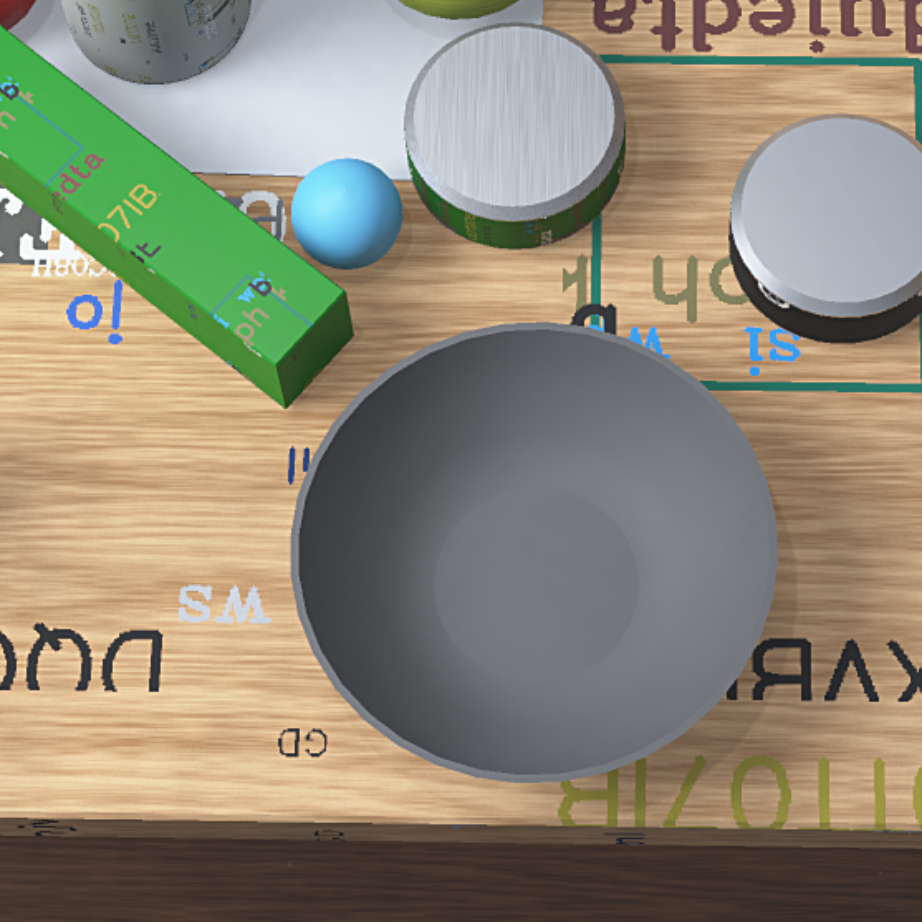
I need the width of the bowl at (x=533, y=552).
0.18 metres
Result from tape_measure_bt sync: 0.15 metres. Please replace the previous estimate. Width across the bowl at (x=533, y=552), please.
0.15 metres
